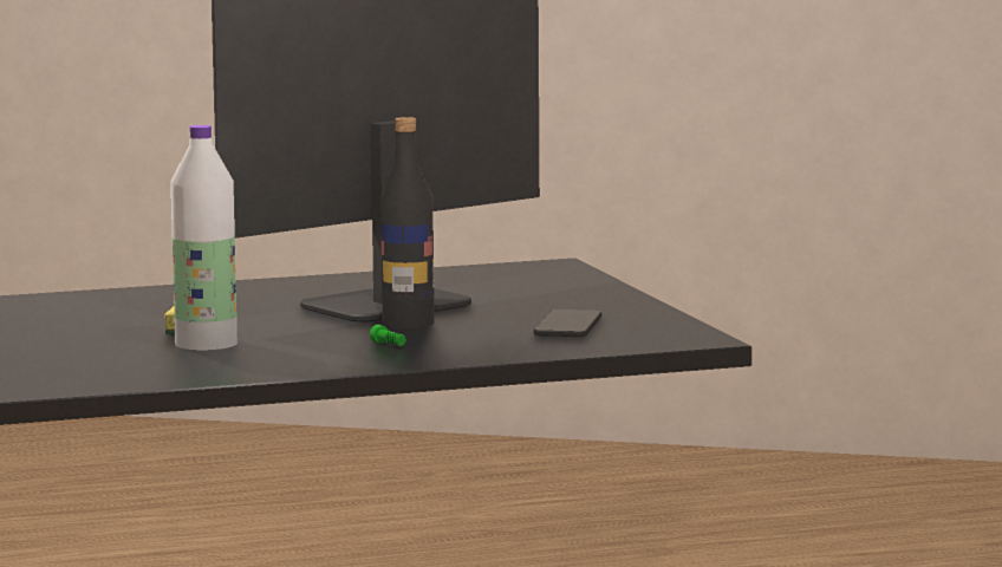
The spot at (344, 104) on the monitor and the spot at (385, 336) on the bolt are 40 cm apart.
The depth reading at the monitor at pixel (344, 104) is 458 cm.
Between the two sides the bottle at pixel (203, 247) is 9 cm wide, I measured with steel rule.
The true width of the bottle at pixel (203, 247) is 9 cm.
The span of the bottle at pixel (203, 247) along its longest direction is 33 cm.
